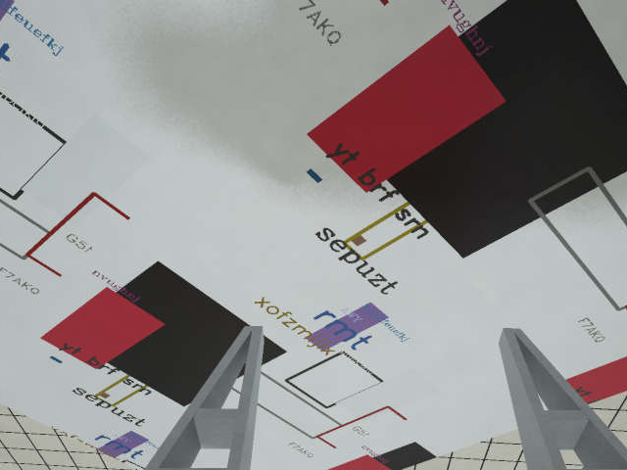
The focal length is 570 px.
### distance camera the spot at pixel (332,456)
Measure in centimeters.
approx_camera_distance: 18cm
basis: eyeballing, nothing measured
21.2

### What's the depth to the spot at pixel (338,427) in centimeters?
19.8

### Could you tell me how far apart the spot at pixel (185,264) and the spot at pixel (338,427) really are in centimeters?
8.7

